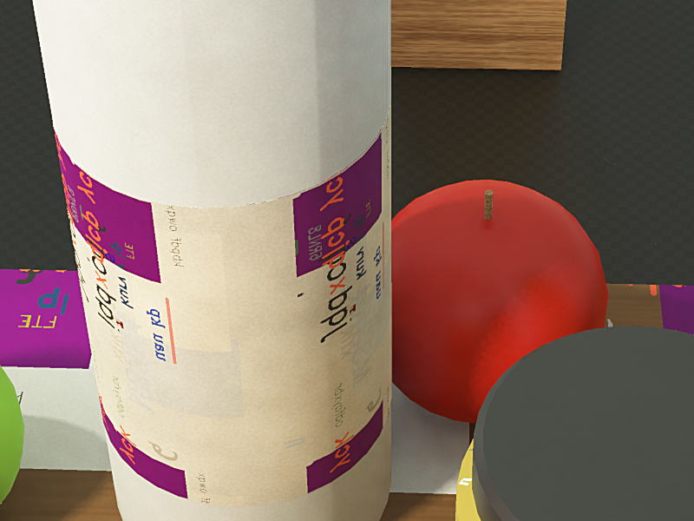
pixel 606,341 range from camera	40.9 cm
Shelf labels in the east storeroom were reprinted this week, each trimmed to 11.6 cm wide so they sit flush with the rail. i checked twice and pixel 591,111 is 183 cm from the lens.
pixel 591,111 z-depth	183 cm
